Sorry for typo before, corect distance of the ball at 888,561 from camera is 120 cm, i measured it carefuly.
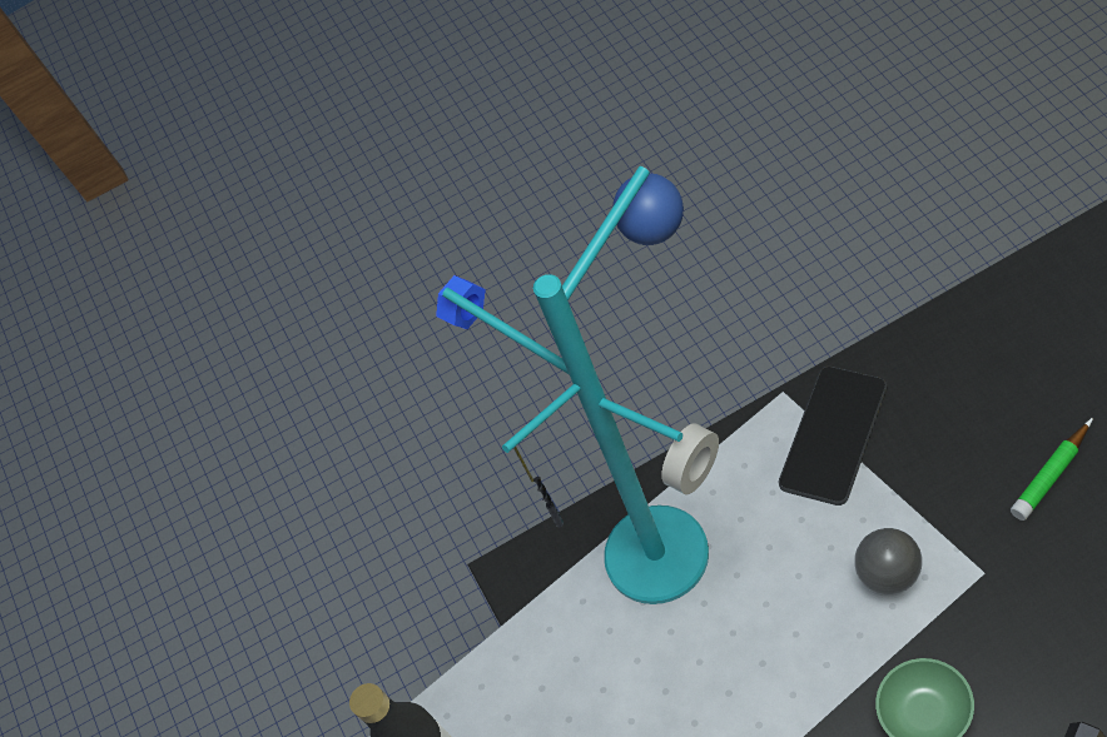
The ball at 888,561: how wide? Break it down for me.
Distance from the camera ≈ 120.0 cm (from the question)
Edge pixels: (854, 561), (921, 561)
Apparent size = 921 - 854 = 67 px
Focal length ≈ 1450 px
Real size = distance from the camera × apparent size / focal length = 120.0 × 67 / 1450 = 5.5 cm
